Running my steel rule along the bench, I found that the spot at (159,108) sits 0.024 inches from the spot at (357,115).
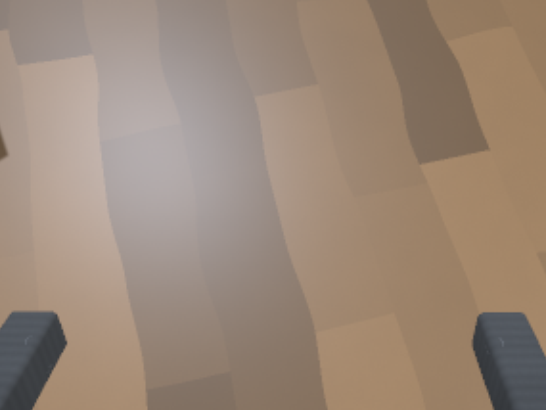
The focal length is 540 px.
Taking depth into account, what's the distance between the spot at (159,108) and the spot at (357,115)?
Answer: That 0.024 inches doesn't fit this picture. I'd estimate 2.8 inches.
